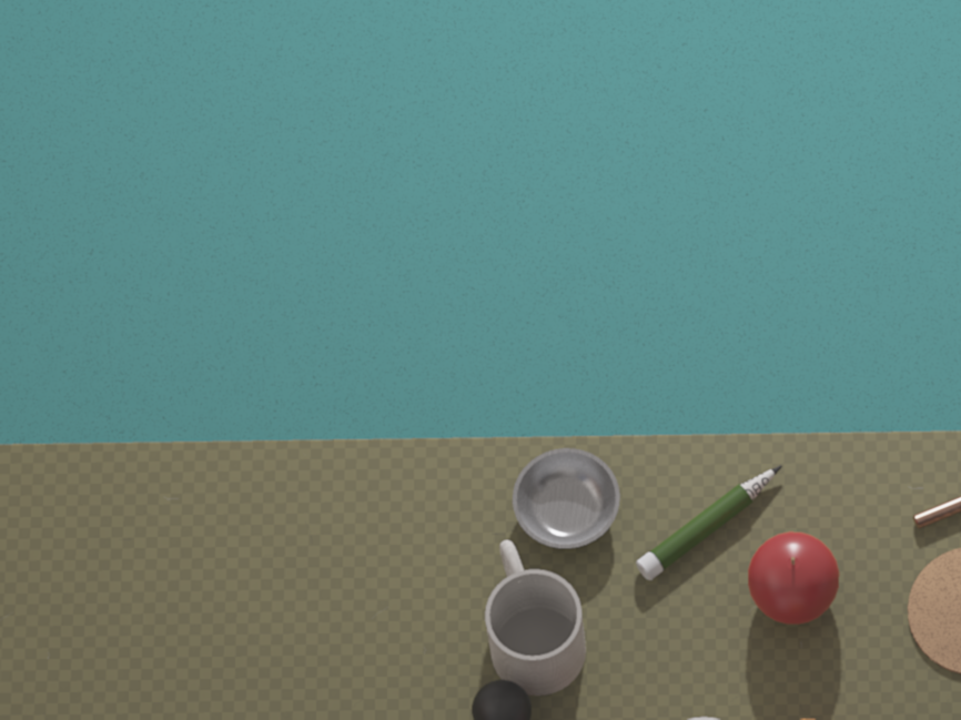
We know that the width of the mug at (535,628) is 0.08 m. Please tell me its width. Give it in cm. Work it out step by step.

Physical size ≈ 8.0 cm (your figure)
So the width is 8.0 cm.
